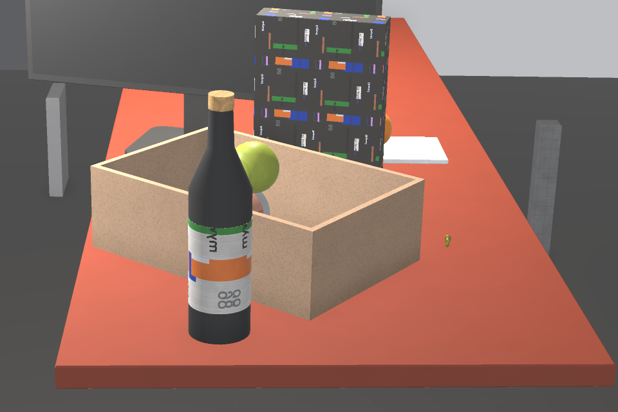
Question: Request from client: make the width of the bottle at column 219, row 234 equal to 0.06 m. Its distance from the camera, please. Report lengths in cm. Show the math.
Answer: Actual span ≈ 7.5 cm
Edges: (188, 217), (252, 217)
Span in the image = 252 - 188 = 64 px
Focal length ≈ 1340 px
Distance from the camera = focal length × actual span / span in the image = 1340 × 7.5 / 64 = 157.0 cm
